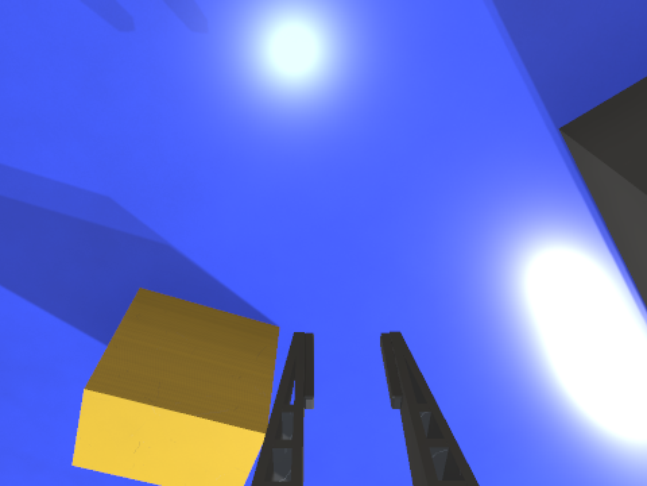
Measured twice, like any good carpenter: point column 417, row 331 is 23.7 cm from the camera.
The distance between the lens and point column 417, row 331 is 23.7 cm.
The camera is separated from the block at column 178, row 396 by 18.3 cm.
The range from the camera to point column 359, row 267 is 21.9 cm.
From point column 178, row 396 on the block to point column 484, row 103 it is 15.6 cm.
